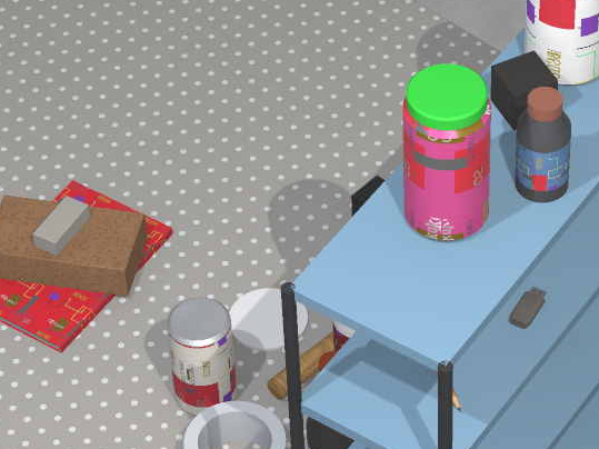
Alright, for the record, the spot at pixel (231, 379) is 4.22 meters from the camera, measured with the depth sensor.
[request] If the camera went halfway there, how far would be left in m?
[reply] 2.11 meters
